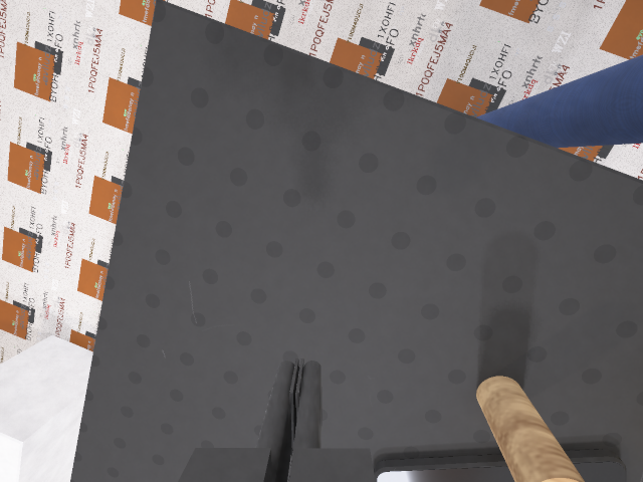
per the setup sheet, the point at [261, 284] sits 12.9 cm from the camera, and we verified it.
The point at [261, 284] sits 12.9 cm from the camera.
